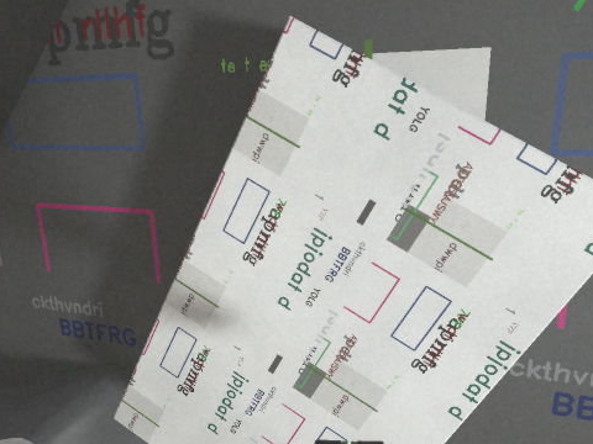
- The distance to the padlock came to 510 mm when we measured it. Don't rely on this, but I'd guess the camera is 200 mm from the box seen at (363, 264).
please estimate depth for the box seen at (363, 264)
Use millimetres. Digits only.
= 145
